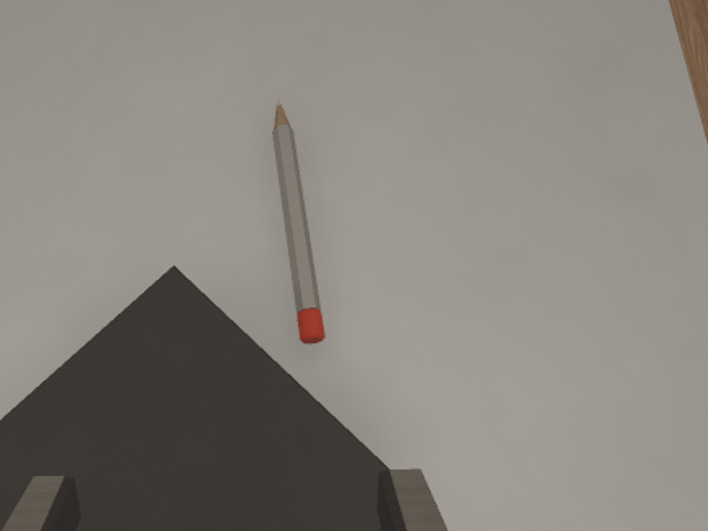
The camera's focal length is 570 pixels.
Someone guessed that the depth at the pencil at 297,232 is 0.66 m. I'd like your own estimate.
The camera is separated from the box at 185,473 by 0.167 m.
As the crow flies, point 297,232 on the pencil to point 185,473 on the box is 0.106 m.
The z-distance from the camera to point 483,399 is 0.23 m.
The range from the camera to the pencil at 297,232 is 0.236 m.
